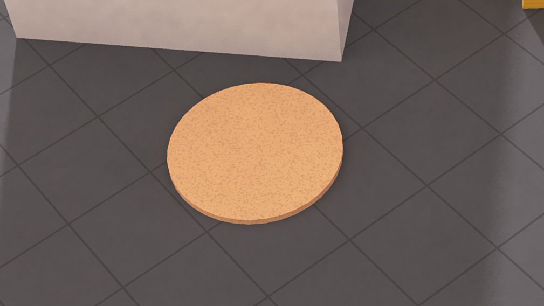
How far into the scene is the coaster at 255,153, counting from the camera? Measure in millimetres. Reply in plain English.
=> The coaster at 255,153 sits about 742 mm away.
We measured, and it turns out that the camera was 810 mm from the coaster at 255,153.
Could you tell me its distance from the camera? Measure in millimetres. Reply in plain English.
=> Depth: 810 mm.
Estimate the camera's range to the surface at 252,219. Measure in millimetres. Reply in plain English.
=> The camera is 779 mm from the surface at 252,219.
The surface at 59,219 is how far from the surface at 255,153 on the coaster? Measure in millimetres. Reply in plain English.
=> 123 mm
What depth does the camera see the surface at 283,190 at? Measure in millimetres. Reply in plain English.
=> The camera is 790 mm from the surface at 283,190.
